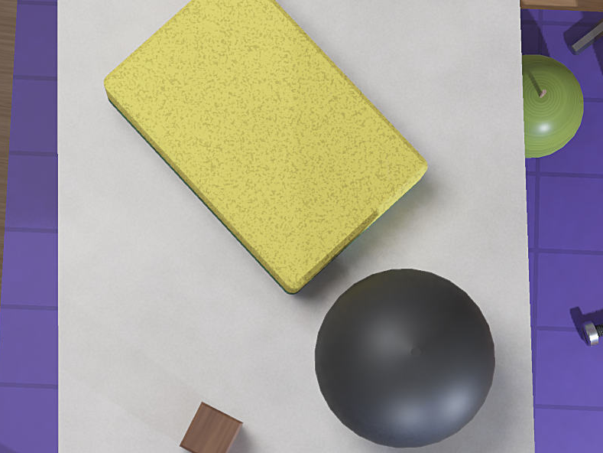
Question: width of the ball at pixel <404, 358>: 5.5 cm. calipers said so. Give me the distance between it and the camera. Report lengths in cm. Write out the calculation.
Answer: True span ≈ 5.5 cm, as given
Edges: (332, 306), (477, 411)
Span in the image = √((477 - 332)² + (411 - 306)²) = 179 px
Focal length ≈ 1570 px
Distance from the camera = focal length × true span / span in the image = 1570 × 5.5 / 179 = 48.2 cm
